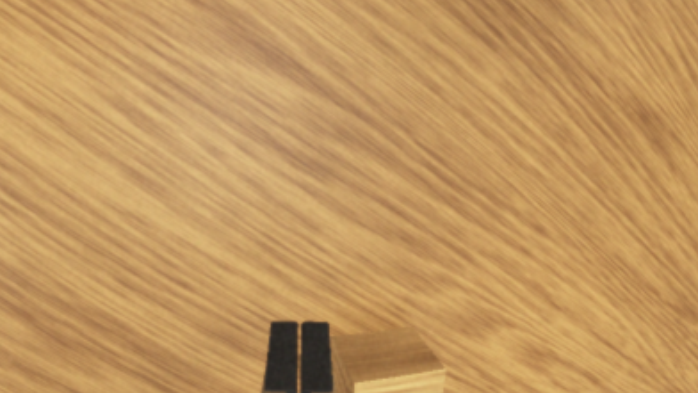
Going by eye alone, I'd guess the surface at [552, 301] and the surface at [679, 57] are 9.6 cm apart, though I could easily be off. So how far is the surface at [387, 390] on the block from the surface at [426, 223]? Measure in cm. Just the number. 6.2
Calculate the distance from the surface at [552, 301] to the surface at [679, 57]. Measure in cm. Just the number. 12.5
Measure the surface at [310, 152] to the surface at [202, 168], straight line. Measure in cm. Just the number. 3.6
